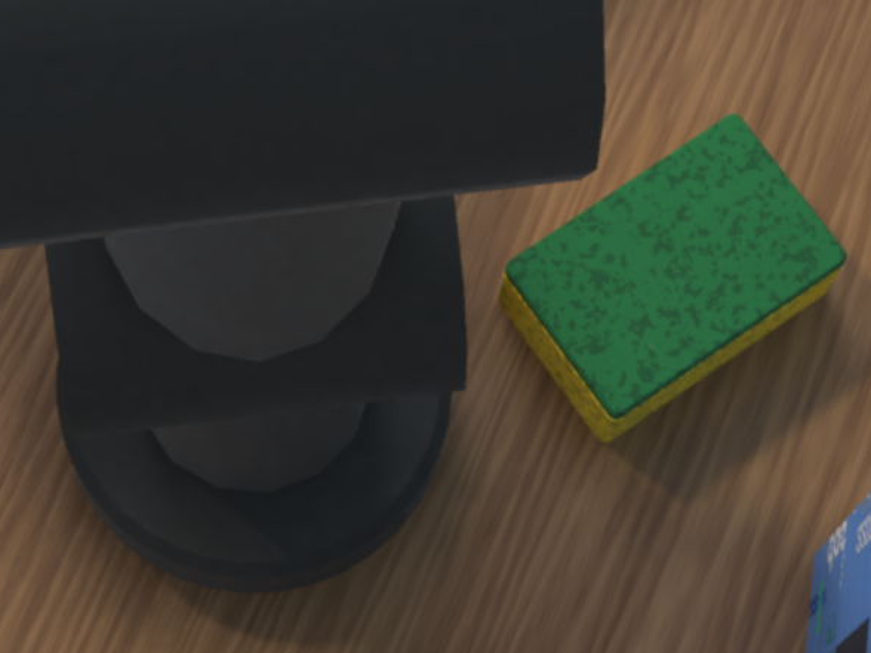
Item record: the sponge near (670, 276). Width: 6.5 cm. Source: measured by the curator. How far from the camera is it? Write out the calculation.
True size ≈ 6.5 cm (your figure)
Edge pixels: (613, 191), (728, 358)
Size in pixels = √((728 - 613)² + (358 - 191)²) = 203 px
Focal length ≈ 2920 px
Distance from the camera = focal length × true size / size in pixels = 2920 × 6.5 / 203 = 93.5 cm
